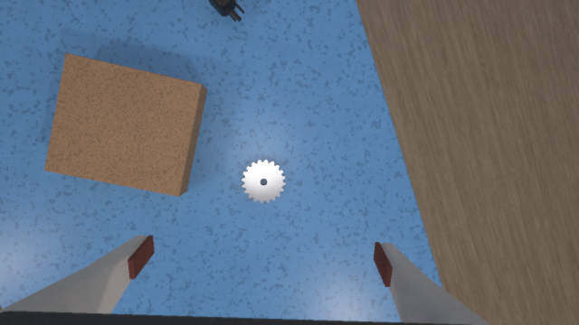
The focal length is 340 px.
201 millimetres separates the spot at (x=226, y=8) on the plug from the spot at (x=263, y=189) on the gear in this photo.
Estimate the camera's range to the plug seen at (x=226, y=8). 359 millimetres from the camera.
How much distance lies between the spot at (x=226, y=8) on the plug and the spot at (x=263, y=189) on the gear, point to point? The answer is 201 millimetres.
